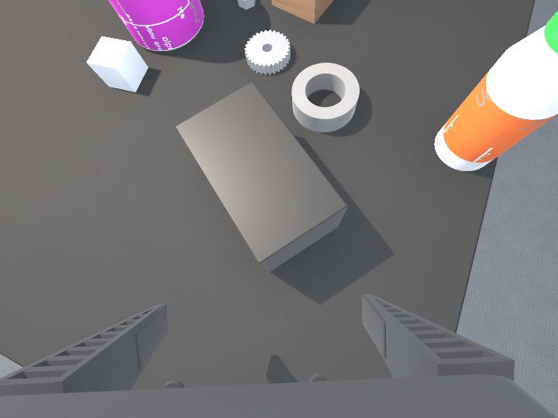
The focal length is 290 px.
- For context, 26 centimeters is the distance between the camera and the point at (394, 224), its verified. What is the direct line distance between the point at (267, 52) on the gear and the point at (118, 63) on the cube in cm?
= 15.6
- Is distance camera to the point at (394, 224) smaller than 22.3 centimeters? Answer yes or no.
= No.
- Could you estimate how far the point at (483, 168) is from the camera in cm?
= 26.8
